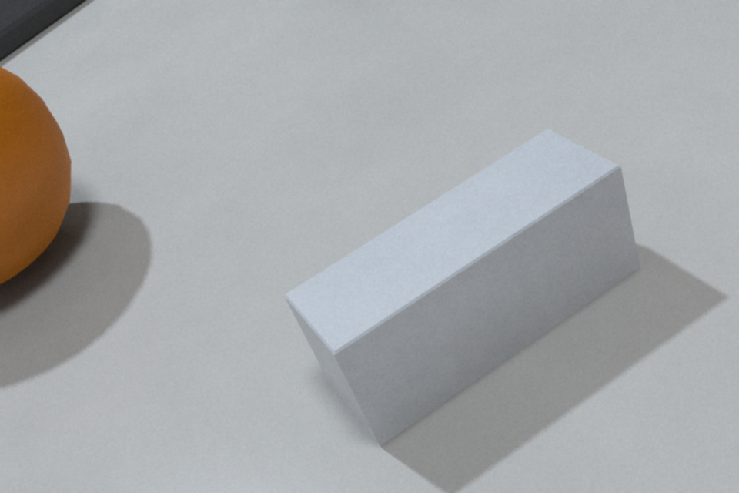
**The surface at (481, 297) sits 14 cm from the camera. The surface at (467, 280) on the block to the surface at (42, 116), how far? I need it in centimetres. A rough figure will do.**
12 cm

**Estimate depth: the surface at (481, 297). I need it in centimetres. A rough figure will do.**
14 cm, as you mentioned.

